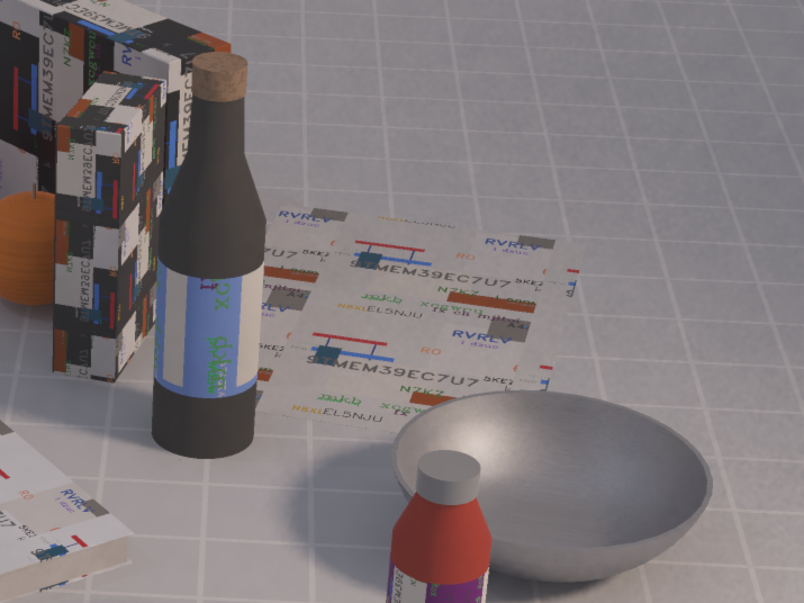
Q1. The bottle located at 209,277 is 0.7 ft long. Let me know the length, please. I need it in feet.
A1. It's 0.7 ft long.

